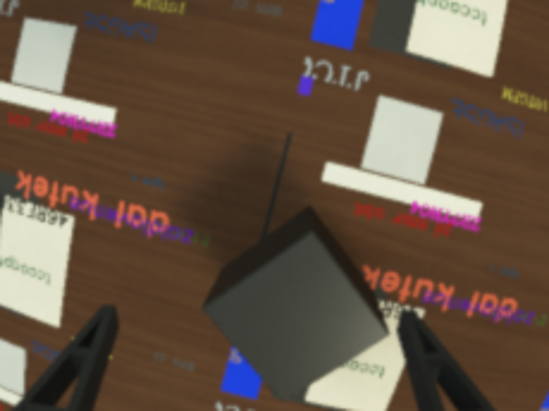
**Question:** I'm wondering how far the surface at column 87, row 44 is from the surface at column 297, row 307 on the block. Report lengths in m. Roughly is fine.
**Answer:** 0.16

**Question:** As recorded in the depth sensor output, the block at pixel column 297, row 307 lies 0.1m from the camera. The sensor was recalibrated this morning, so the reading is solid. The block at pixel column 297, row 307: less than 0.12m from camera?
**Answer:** Yes.

